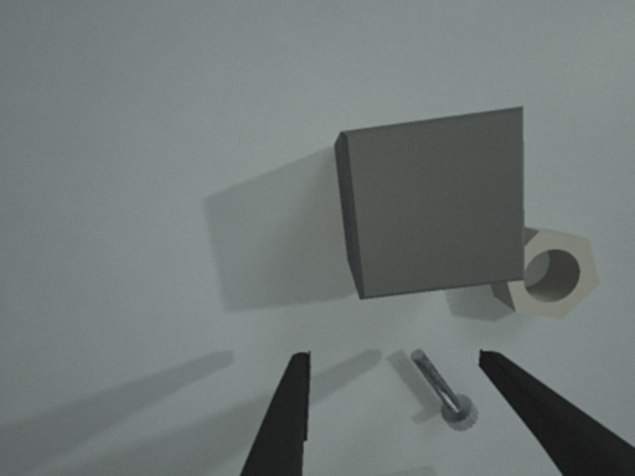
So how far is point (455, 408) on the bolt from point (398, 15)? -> roughly 12.8 centimetres
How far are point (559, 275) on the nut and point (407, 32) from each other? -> roughly 9 centimetres
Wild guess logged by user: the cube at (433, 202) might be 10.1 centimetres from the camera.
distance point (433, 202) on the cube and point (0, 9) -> roughly 13.6 centimetres
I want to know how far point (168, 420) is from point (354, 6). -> roughly 15.6 centimetres
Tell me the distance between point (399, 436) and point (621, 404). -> roughly 8.3 centimetres
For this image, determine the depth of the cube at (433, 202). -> roughly 7.1 centimetres
